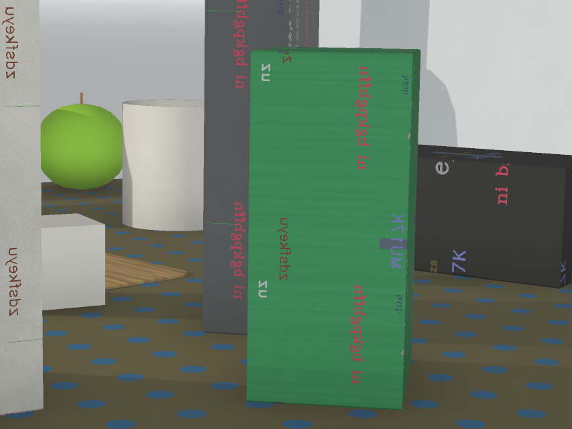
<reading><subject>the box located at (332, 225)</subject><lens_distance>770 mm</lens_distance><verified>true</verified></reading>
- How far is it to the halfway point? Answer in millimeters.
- 385 mm
